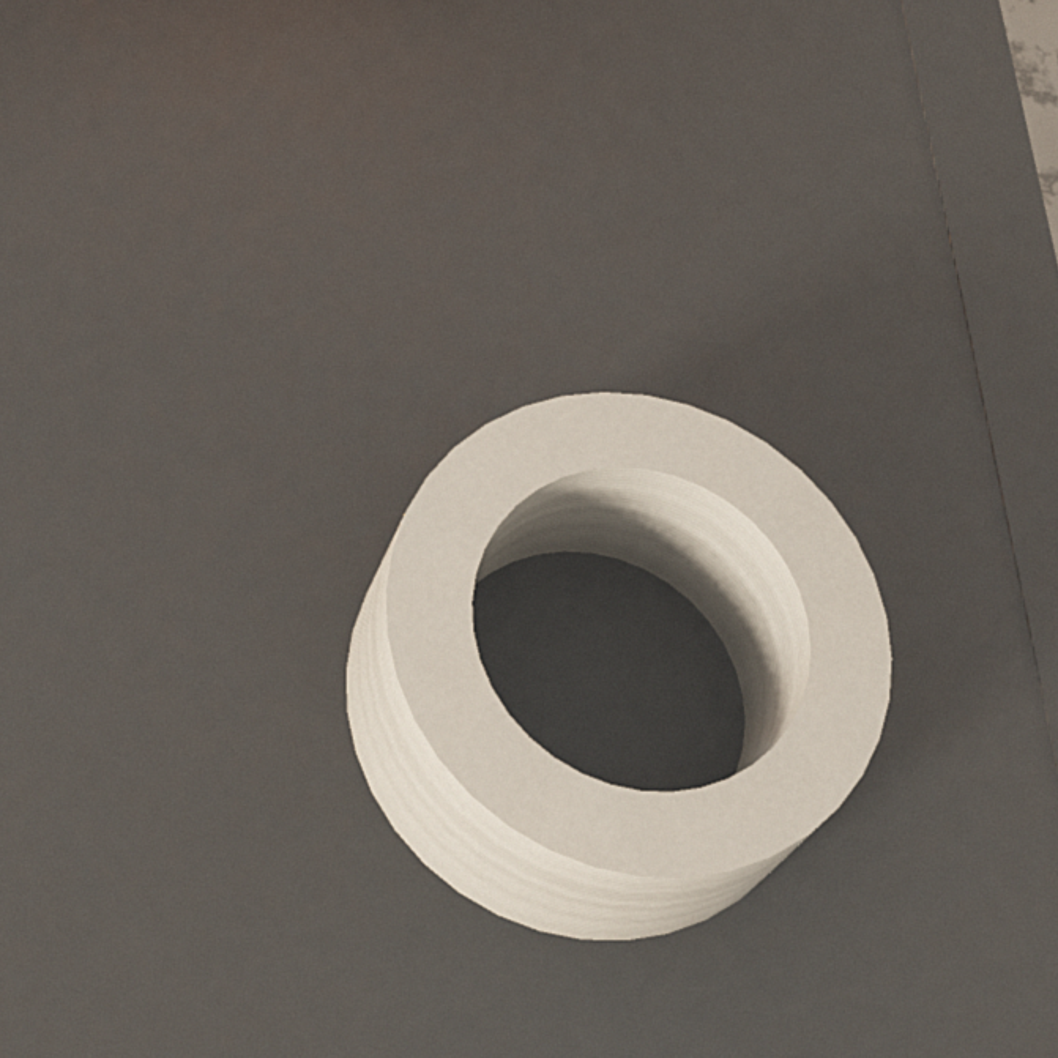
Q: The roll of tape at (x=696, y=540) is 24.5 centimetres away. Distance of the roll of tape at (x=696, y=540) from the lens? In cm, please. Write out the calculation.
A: Depth = 24.5 cm (your figure)
No estimate is needed, so the answer is 24.5 cm.
